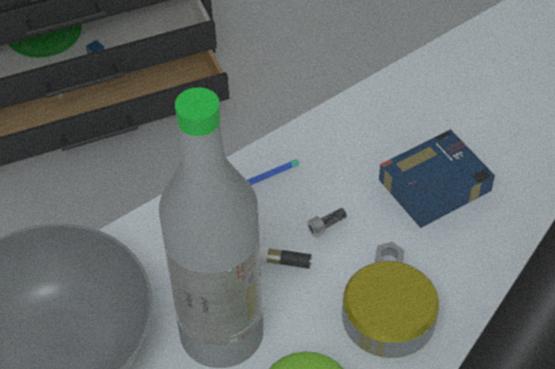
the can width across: 0.083 metres
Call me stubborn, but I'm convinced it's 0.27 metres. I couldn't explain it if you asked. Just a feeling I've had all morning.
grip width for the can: 0.083 metres
